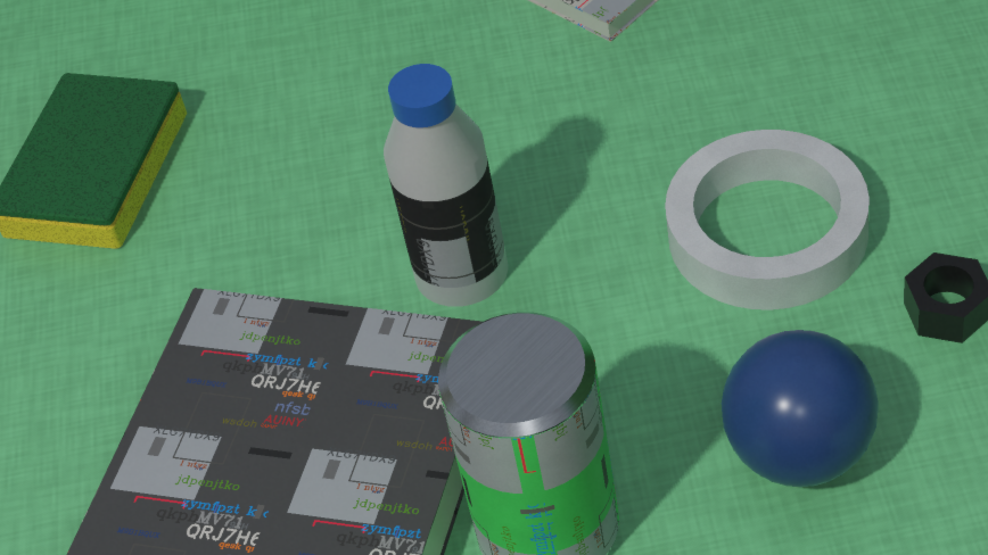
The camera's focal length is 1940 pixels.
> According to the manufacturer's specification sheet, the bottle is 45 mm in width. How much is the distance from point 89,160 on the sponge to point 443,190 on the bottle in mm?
I get 225 mm.
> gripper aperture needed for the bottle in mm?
45 mm
